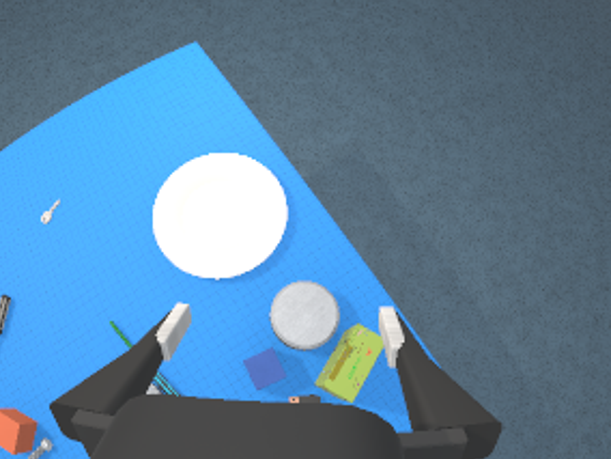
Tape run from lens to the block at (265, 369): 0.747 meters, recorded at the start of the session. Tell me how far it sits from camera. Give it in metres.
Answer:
The distance from the camera to the block at (265, 369) is 0.747 m.
